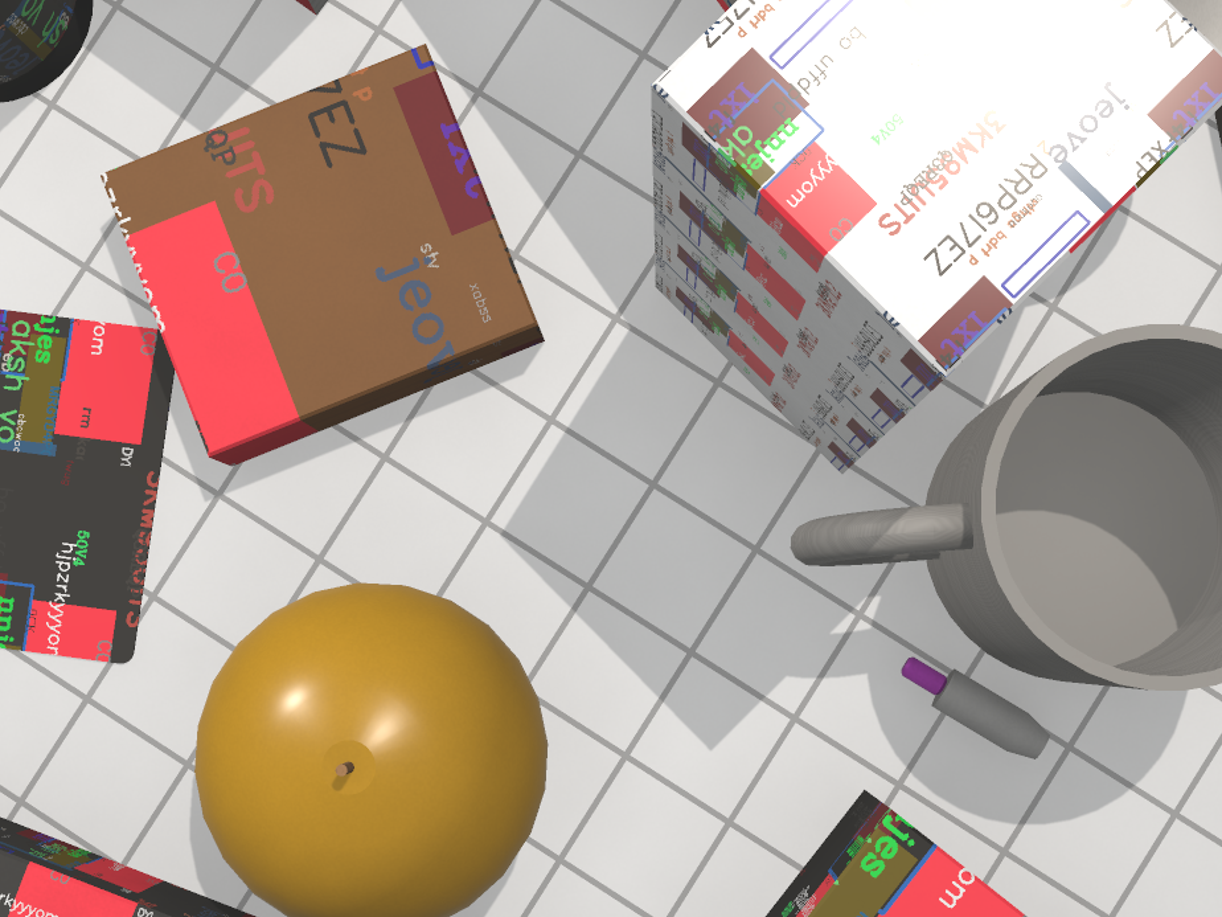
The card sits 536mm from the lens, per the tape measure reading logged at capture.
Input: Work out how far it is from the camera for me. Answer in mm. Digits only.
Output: 536
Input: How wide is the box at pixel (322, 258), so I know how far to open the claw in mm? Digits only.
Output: 86
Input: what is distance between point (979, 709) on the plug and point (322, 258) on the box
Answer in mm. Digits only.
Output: 195
